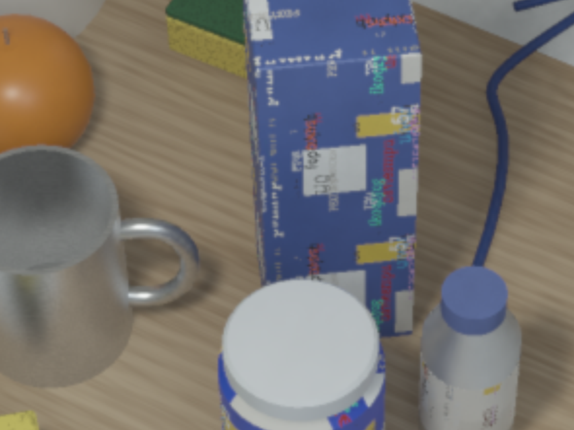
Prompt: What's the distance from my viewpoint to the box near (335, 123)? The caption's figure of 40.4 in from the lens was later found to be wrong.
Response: It's about 41.8 in away.

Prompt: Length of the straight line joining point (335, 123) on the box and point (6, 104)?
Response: It's about 8.8 in.

